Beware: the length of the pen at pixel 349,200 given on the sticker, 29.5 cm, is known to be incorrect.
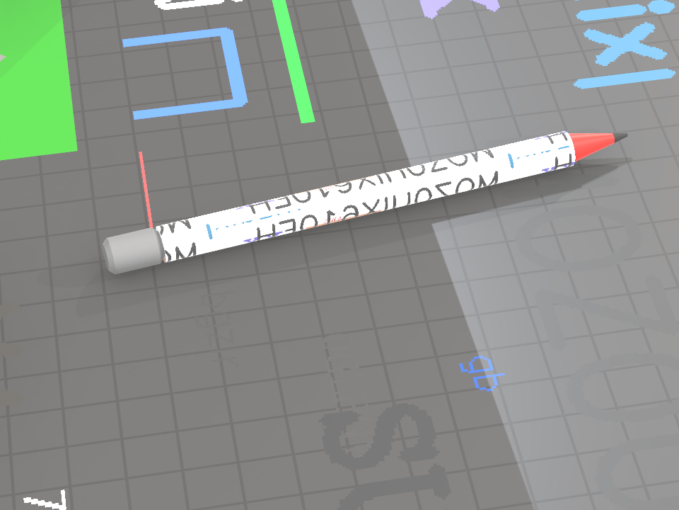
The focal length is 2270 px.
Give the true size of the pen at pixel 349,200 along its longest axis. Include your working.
Depth ≈ 45.4 cm
Edge pixels: (104, 257), (626, 134)
Span in the image = √((626 − 104)² + (257 − 134)²) = 536 px
Actual span = depth × span in the image / focal length = 45.4 × 536 / 2270 = 10.7 cm
